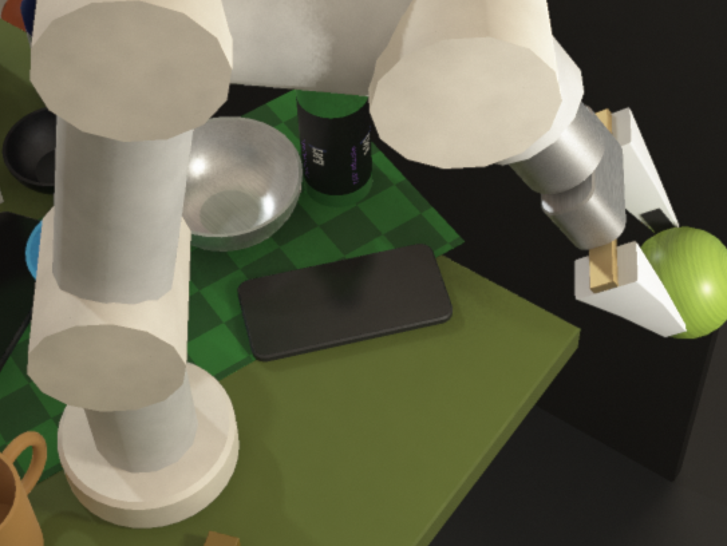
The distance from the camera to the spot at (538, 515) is 1.878 metres.
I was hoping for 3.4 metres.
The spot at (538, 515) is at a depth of 1.878 metres.
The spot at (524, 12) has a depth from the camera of 0.774 metres.
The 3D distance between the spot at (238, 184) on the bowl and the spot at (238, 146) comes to 0.031 metres.
